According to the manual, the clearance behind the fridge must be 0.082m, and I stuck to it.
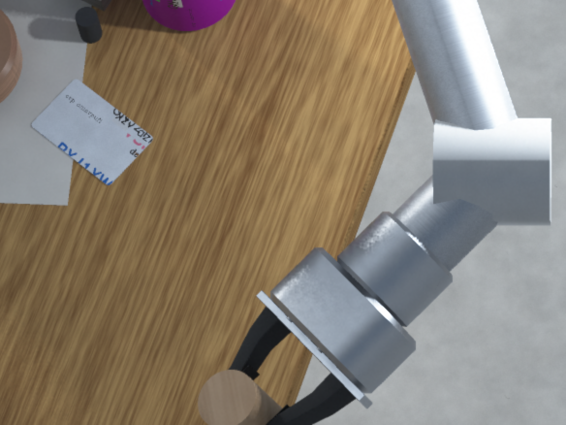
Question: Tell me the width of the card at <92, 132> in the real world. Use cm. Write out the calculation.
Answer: Depth ≈ 249.3 cm
Edges: (71, 157), (112, 105)
Apparent size = sqrt((112 - 71)^2 + (157 - 105)^2) = 66 px
Focal length ≈ 3140 px
Physical size = depth * apparent size / focal length = 249.3 * 66 / 3140 = 5.2 cm
